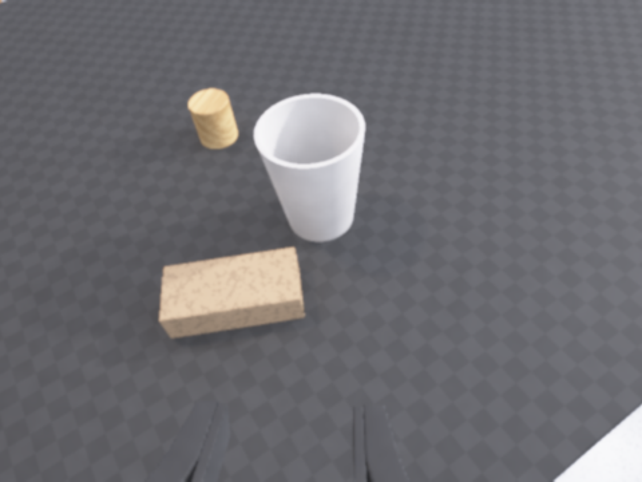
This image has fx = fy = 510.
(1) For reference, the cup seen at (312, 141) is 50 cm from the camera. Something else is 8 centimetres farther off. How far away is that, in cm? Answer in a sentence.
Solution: That comes to 58 centimetres.
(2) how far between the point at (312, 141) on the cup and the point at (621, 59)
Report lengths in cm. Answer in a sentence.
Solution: It comes to 44.5 centimetres.
